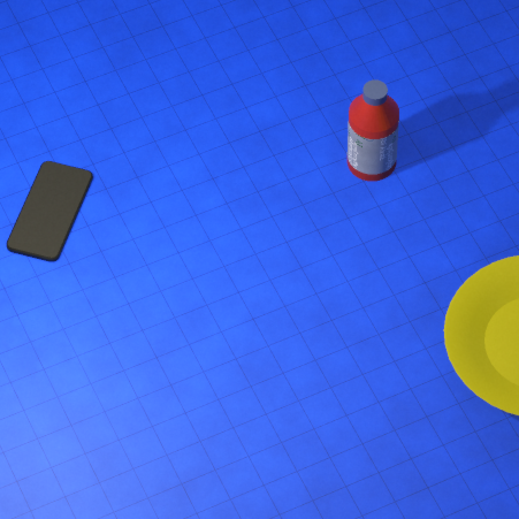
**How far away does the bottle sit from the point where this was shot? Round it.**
Somewhere near 313 cm.

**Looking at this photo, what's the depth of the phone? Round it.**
316 cm or so.

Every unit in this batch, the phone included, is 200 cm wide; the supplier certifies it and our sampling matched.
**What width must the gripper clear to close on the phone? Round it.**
About 7 cm, going by the photo. Is 200 cm a typo?

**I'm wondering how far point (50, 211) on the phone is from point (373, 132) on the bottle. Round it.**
Straight line: 41 cm.

